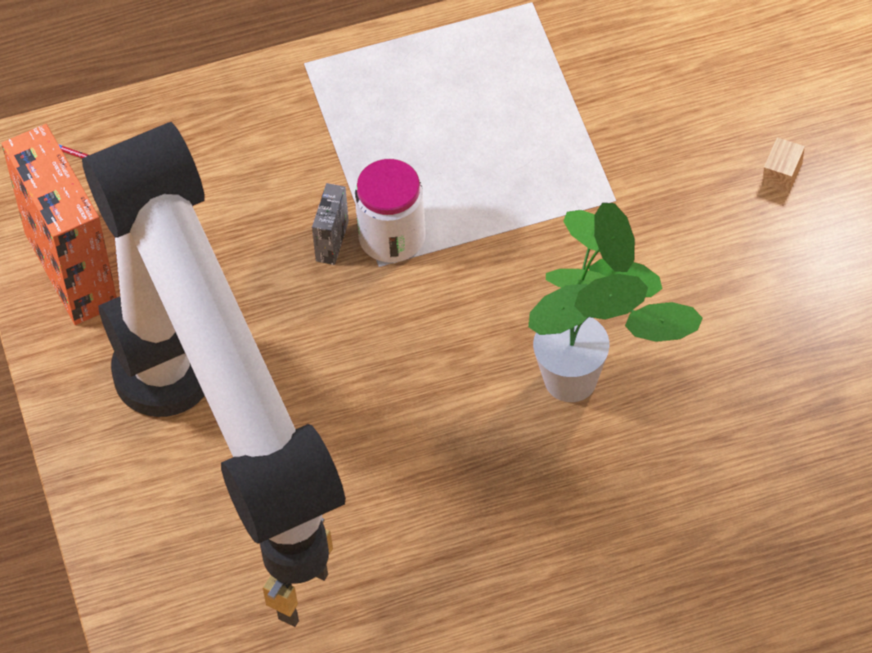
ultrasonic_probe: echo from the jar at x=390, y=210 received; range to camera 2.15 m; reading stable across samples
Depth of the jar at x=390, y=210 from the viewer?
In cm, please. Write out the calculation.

Distance from the camera = 215.0 cm (from the question)
No estimate is needed, so the answer is 215.0 cm.
